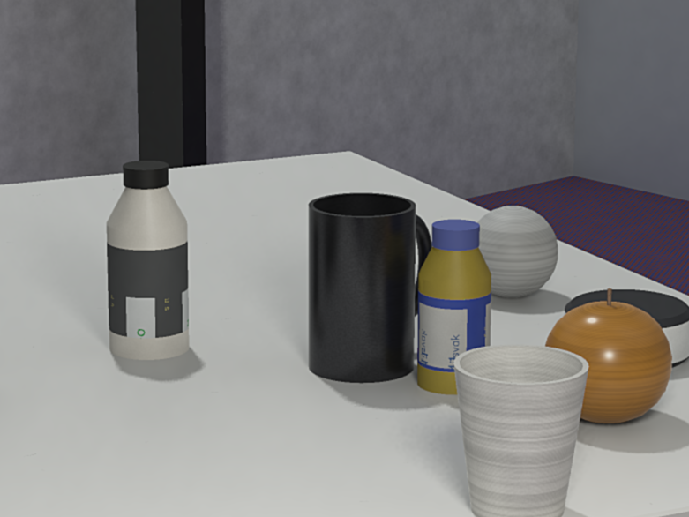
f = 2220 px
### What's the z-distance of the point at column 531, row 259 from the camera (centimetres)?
158.4 centimeters.

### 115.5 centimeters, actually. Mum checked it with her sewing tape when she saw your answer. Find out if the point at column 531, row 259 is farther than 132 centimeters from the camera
No.

